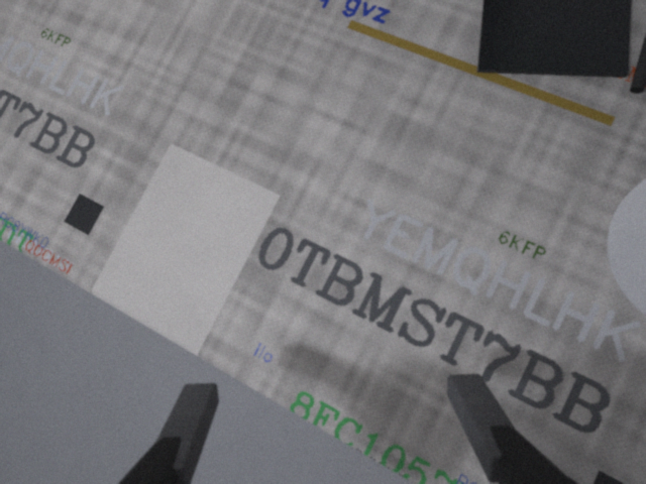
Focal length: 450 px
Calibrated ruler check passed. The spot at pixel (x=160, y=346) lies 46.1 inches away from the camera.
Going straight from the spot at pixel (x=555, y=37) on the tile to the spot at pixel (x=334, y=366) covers 8 inches.
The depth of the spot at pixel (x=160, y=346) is 46.1 inches.
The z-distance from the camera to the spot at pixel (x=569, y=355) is 8.4 inches.
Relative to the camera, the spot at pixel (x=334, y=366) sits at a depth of 9.1 inches.
